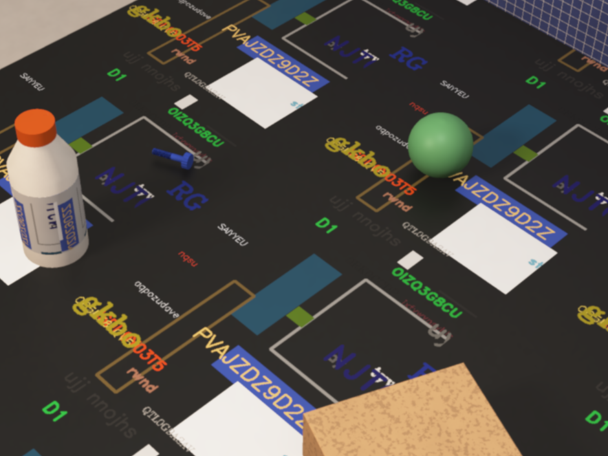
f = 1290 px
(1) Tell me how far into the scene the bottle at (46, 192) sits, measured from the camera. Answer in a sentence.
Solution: Its depth is about 99.6cm.
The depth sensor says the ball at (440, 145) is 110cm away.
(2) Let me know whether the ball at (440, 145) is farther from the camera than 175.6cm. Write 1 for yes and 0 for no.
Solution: 0
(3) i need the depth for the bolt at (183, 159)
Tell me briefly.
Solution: 113.5cm from the camera.
